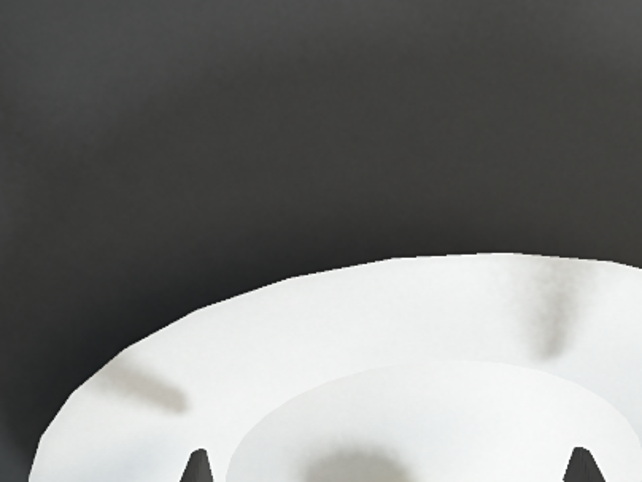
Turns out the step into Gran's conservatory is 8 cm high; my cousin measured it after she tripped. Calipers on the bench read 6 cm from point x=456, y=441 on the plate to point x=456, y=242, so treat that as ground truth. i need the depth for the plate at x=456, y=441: 15.2 cm
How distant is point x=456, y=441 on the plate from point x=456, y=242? 6 cm
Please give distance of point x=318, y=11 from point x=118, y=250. 6.1 cm
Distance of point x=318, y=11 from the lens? 9.4 cm
